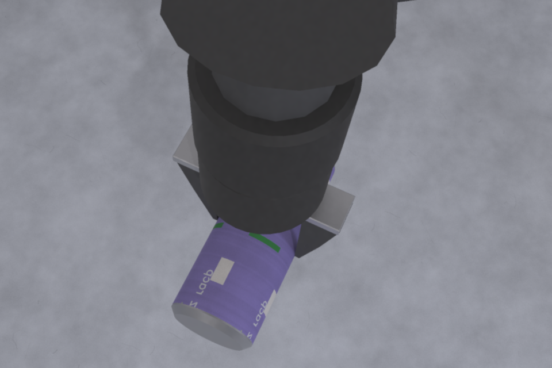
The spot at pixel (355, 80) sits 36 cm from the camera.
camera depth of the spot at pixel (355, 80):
36 cm.
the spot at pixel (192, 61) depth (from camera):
36 cm.
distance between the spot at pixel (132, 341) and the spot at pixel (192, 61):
68.7 cm.
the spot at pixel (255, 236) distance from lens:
55.8 cm.
